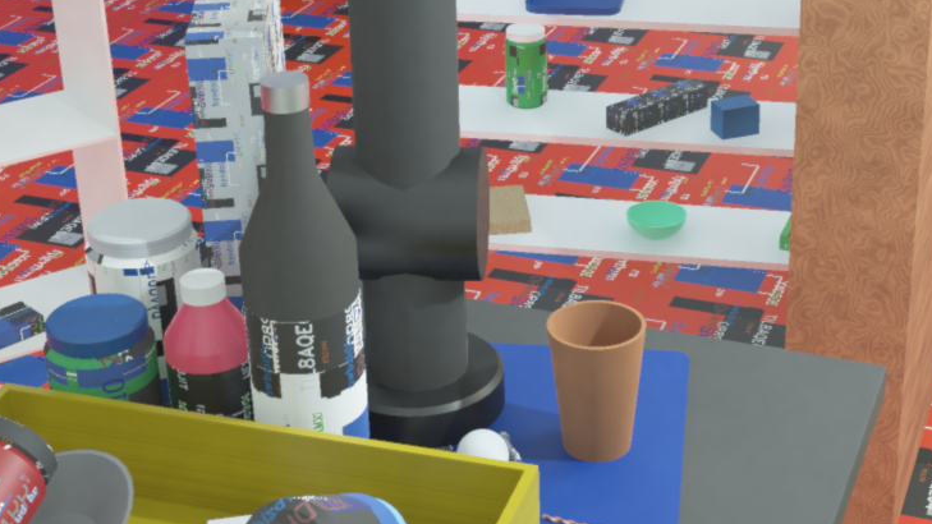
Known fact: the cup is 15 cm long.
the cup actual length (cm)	15
